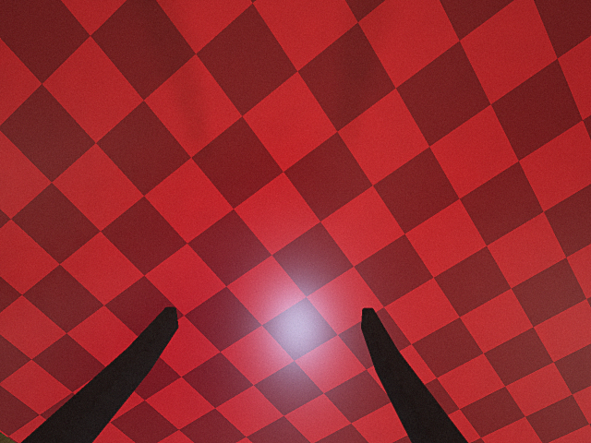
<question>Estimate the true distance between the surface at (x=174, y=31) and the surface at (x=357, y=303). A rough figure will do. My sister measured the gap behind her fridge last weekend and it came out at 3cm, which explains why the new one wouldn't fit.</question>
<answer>About 18cm, straight-line.</answer>
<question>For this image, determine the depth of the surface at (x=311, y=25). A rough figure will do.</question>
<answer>The camera is 14cm from the surface at (x=311, y=25).</answer>
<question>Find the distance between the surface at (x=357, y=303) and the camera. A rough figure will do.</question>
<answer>19cm from the camera.</answer>
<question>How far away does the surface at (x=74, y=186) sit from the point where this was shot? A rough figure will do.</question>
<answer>I'd estimate 16cm.</answer>
